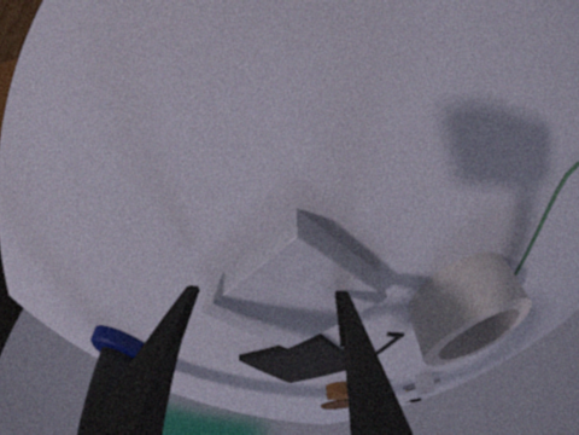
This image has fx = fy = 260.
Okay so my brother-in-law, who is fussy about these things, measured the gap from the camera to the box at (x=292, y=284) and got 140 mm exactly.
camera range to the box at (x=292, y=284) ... 140 mm.
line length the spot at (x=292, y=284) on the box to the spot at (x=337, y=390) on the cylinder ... 279 mm.
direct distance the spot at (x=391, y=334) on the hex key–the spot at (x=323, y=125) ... 211 mm.
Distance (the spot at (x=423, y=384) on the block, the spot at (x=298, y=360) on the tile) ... 258 mm.
